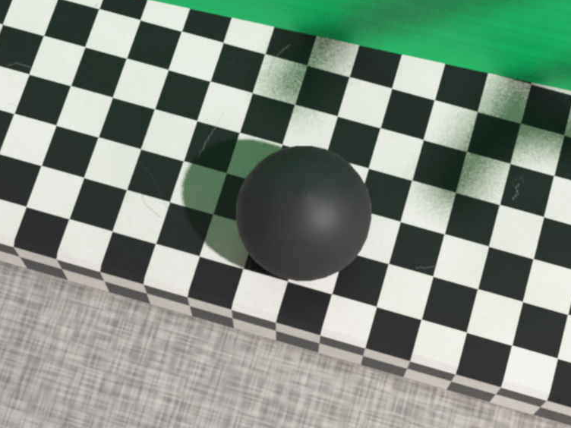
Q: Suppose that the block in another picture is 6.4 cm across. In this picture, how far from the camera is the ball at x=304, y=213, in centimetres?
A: ~40.9 cm.
